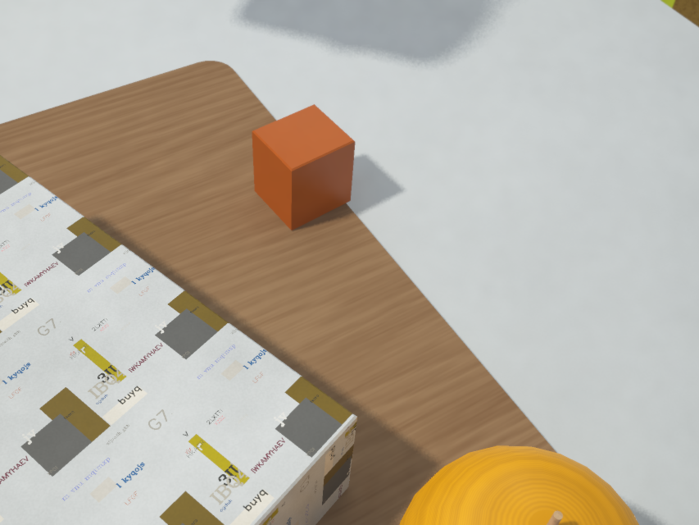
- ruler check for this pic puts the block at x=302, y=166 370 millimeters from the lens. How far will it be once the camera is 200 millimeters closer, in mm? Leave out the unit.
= 170
